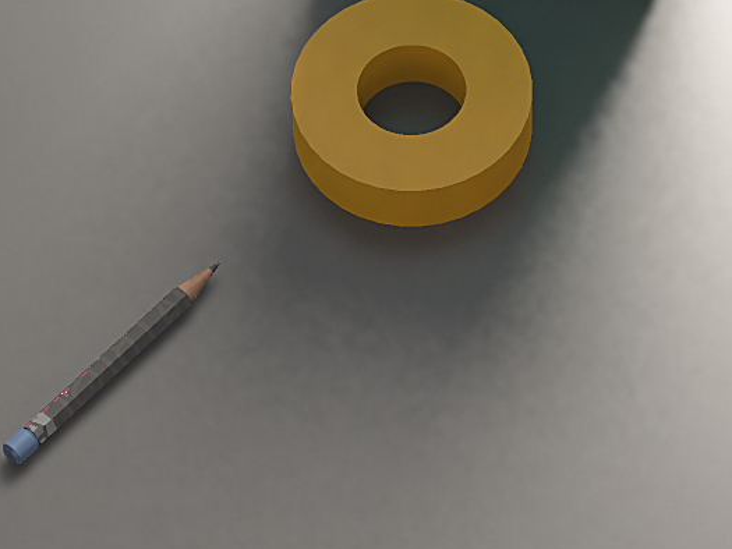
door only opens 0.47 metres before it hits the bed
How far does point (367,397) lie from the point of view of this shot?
Around 1.29 metres.

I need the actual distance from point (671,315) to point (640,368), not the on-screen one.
The distance is about 0.02 metres.

